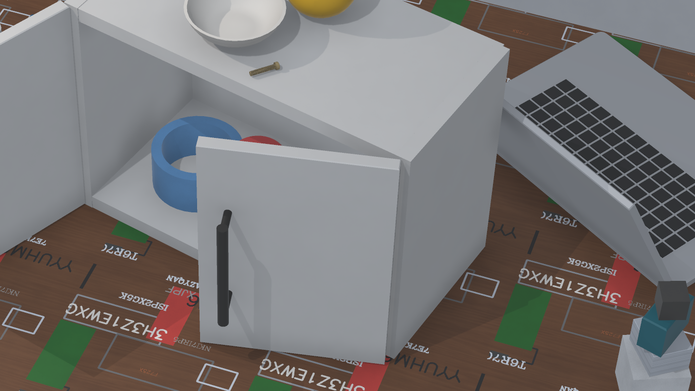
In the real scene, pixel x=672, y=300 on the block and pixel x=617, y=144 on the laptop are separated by 42 cm, point to point.
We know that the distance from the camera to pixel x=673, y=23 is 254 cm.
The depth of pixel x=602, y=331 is 206 cm.
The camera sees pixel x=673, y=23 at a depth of 254 cm.
